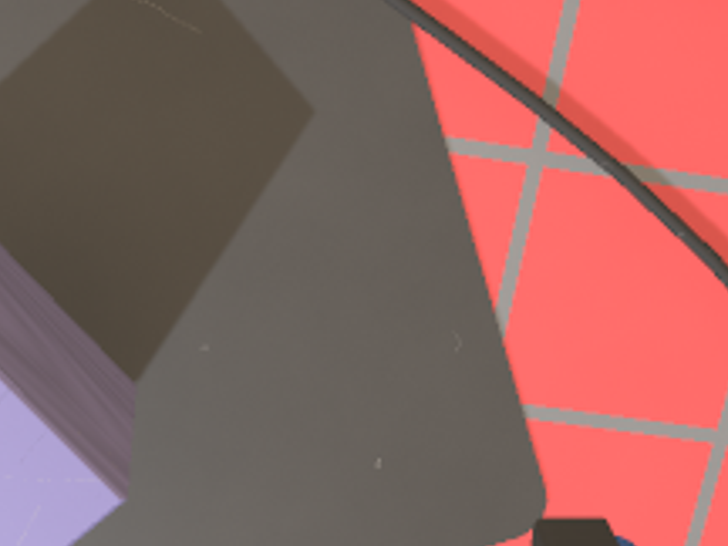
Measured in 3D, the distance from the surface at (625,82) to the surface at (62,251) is 12.1 centimetres.
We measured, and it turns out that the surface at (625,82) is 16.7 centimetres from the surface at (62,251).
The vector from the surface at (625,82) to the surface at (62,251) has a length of 16.7 centimetres.
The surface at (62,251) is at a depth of 33 centimetres.
